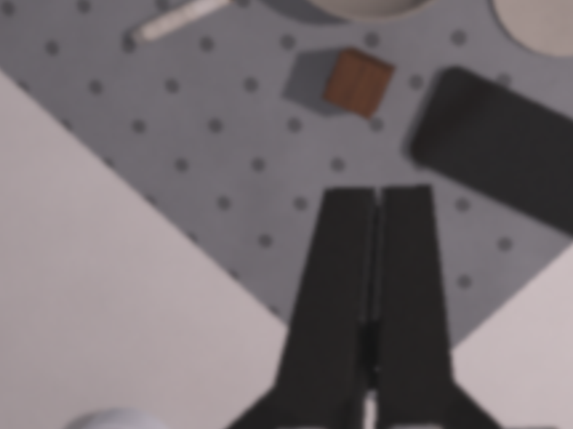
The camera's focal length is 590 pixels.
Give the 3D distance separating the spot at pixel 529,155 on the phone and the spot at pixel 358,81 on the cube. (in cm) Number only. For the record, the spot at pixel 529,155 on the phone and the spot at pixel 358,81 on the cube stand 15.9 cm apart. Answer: 15.9
